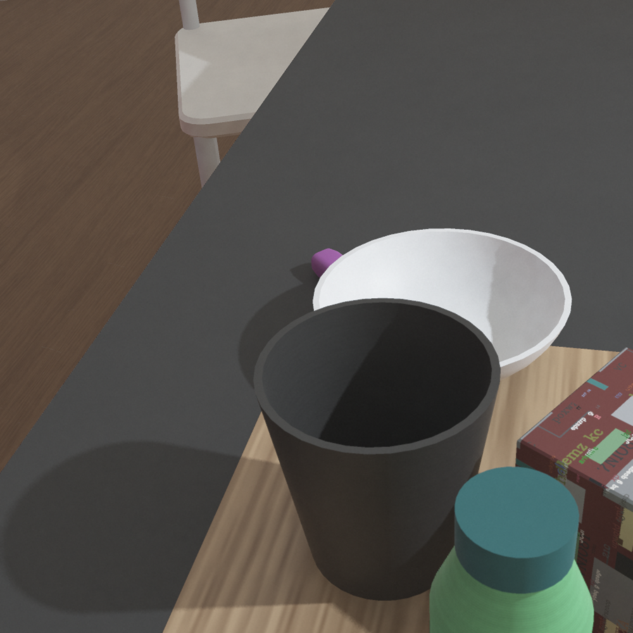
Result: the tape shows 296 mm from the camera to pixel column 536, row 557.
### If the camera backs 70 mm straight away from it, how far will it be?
That comes to 366 mm.

